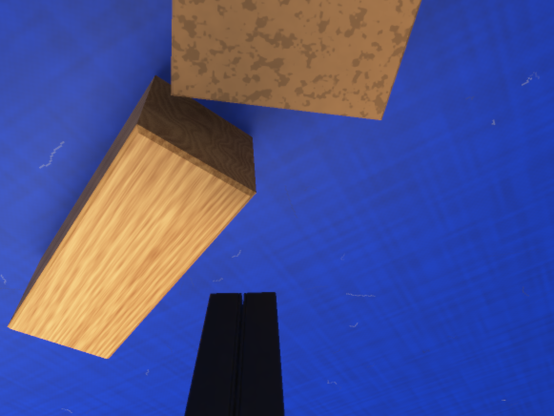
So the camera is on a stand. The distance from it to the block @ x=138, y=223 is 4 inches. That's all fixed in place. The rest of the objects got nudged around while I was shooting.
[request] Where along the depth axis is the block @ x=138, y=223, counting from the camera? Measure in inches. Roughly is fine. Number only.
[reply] 4
